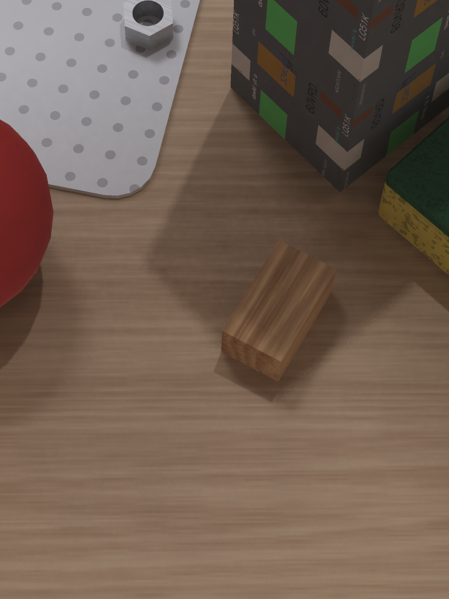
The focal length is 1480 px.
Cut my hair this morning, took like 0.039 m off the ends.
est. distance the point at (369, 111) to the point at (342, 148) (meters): 0.021
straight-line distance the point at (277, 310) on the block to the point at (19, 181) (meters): 0.103
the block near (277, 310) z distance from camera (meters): 0.531
